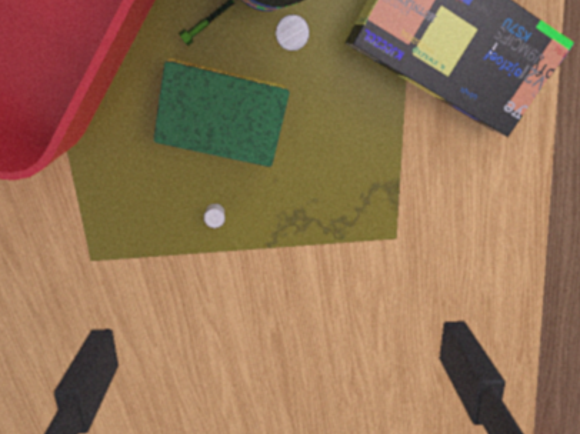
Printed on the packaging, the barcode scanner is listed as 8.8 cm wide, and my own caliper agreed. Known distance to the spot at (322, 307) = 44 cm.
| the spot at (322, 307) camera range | 44 cm. |
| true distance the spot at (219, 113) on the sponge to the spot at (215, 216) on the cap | 8.1 cm. |
